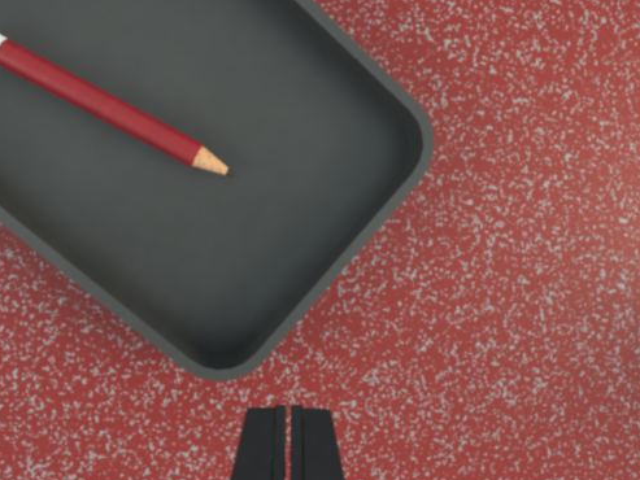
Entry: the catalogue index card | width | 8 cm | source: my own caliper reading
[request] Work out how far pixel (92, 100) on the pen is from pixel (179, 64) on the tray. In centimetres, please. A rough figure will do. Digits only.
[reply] 3
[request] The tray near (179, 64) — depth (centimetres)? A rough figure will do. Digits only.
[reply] 20
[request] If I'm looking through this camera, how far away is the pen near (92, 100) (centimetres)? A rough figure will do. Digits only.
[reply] 18
